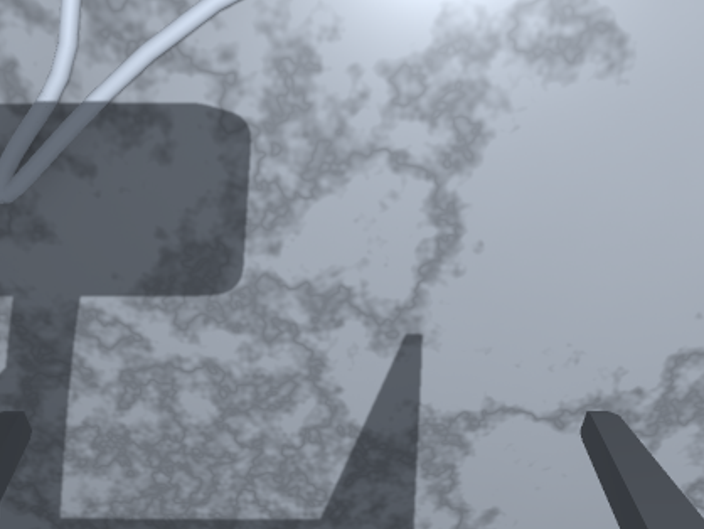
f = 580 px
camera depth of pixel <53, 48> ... 16.6 centimeters.
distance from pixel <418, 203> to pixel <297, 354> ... 7.2 centimeters.
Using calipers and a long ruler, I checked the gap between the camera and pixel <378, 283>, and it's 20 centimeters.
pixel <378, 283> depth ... 20 centimeters.
